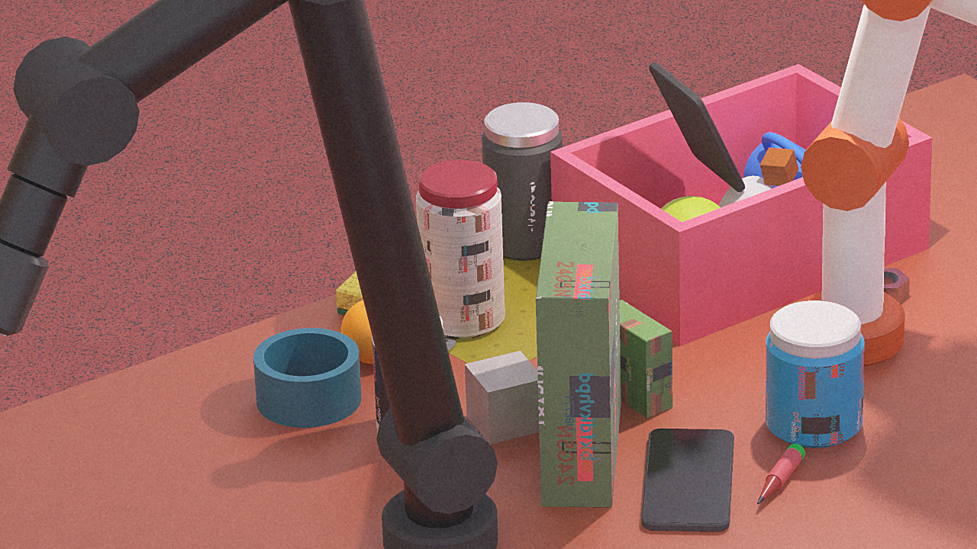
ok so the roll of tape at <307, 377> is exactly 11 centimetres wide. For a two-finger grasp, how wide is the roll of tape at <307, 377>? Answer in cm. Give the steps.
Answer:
Actual span = 11.0 cm (as stated)
No estimate is needed, so the answer is 11.0 cm.
